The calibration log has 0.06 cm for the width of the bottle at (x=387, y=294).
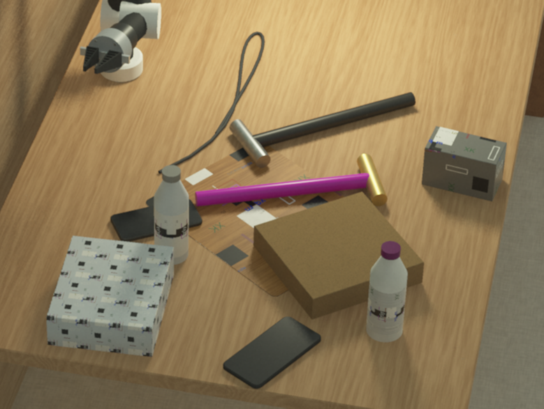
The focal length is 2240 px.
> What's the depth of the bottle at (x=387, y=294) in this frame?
3.43 m
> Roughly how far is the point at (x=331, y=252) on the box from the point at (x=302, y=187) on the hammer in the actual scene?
0.2 m
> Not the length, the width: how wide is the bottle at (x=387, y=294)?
I think there's been a mix-up: it looks like 0.06 m, not 0.06 cm.
